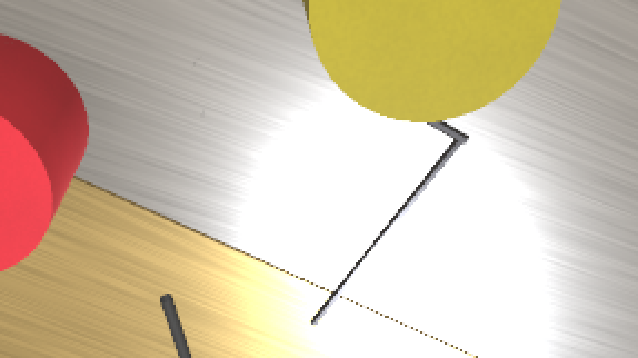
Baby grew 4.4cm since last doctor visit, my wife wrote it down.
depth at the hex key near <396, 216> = 20.5cm
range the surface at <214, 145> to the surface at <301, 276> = 5.7cm
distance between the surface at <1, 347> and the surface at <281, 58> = 14.1cm
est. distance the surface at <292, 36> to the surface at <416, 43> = 9.2cm
